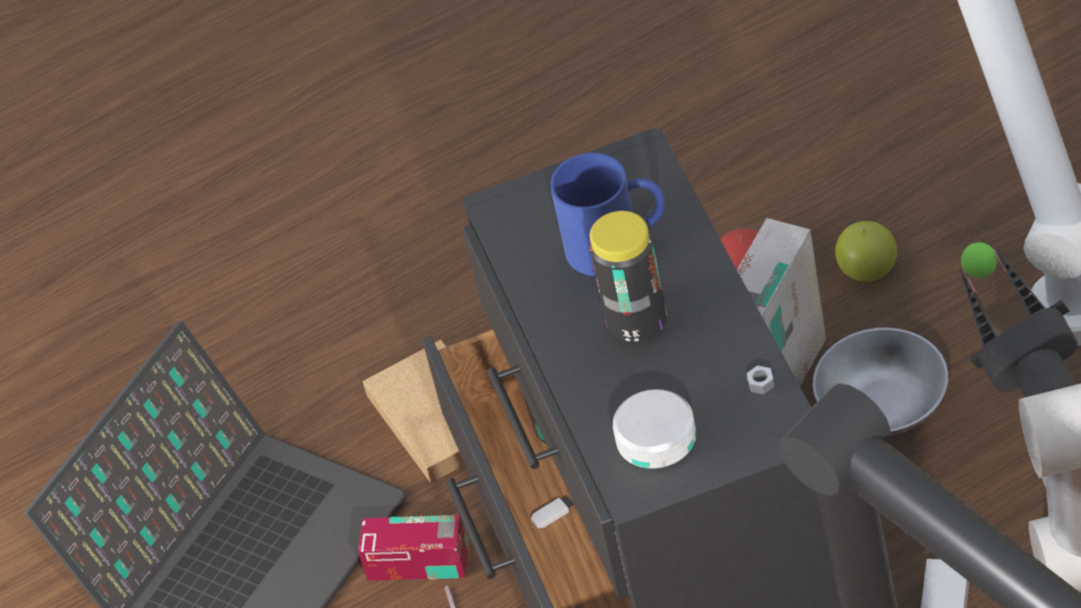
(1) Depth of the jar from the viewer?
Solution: roughly 12.7 feet
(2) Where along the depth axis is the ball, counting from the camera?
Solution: roughly 14.3 feet
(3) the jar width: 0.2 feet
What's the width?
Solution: 0.2 feet
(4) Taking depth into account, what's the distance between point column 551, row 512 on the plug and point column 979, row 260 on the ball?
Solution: roughly 1.8 feet
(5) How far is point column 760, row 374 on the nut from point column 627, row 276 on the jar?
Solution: roughly 0.5 feet
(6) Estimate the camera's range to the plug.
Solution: roughly 12.8 feet
